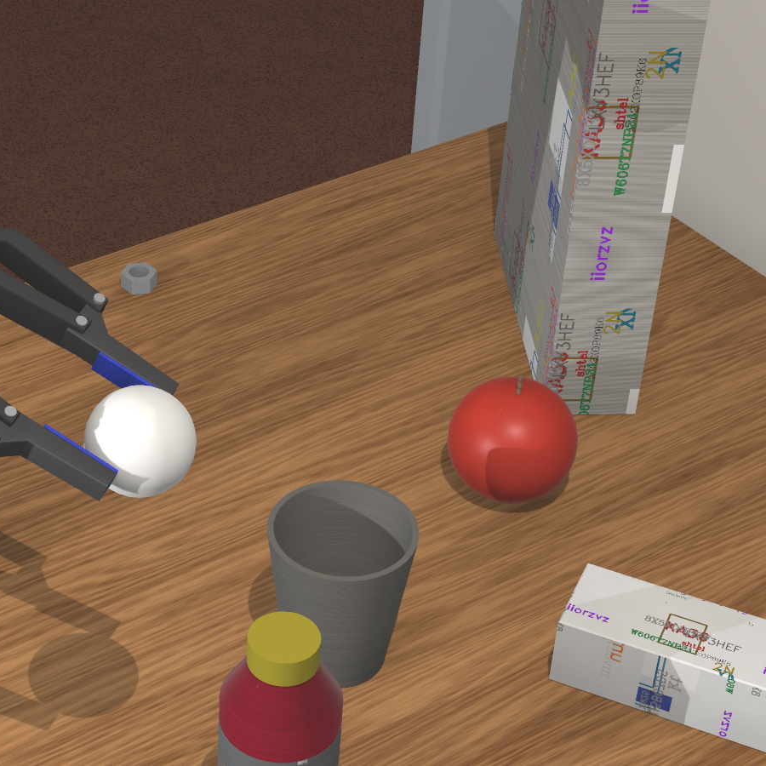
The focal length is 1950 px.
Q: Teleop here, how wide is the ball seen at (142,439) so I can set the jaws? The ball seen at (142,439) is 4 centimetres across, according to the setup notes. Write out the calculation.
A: Actual size = 4.0 cm (given)
Answer: 4.0 cm
